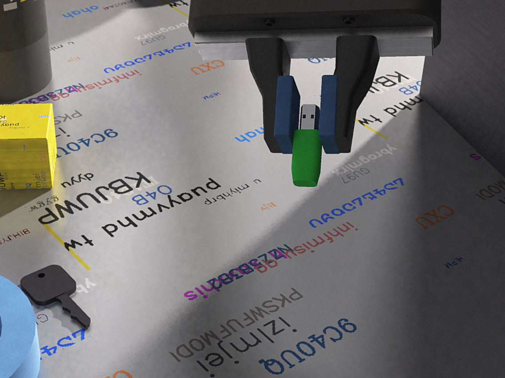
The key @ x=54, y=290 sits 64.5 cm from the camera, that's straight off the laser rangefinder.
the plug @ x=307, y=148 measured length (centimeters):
4.3
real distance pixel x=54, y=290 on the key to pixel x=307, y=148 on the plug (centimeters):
23.8
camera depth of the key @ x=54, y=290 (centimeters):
64.5
